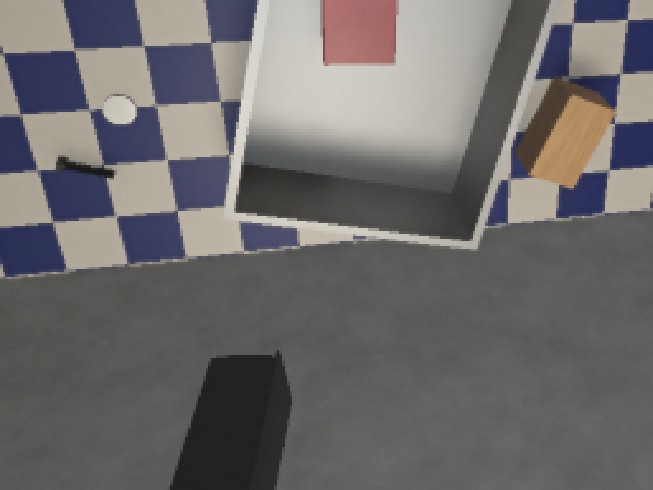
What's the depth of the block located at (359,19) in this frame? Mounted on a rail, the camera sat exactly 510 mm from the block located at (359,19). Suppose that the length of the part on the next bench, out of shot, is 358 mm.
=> It's 510 mm.
